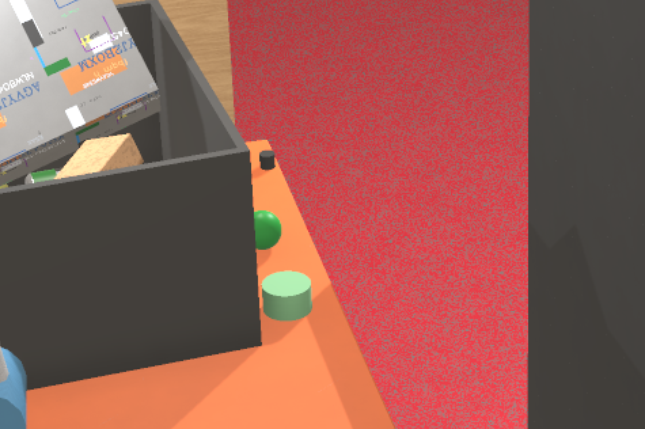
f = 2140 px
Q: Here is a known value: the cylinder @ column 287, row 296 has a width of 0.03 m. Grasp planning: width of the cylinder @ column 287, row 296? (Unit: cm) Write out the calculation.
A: Physical size = 3.0 cm (your figure)
So the width is 3.0 cm.
